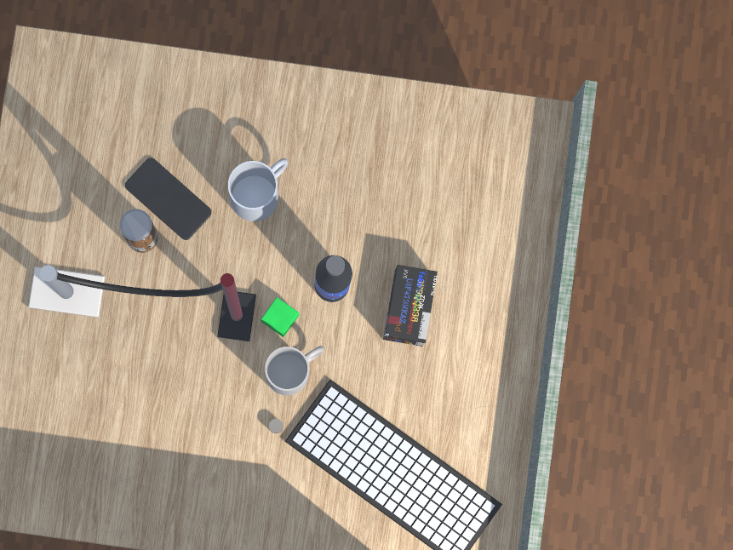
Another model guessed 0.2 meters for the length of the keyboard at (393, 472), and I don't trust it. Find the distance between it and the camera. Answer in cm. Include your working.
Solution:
Physical span ≈ 35.7 cm
Opposite edges: (307, 410), (479, 535)
Span in pixels = √((479 − 307)² + (535 − 410)²) = 213 px
Focal length ≈ 1690 px
Distance from the camera = focal length × physical span / span in pixels = 1690 × 35.7 / 213 = 283.3 cm
